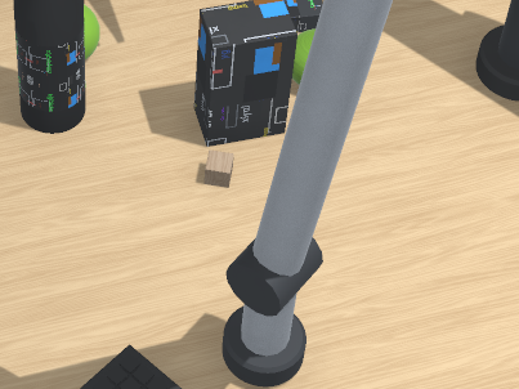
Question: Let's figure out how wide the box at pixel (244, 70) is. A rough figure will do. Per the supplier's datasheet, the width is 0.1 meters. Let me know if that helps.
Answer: 0.1 meters

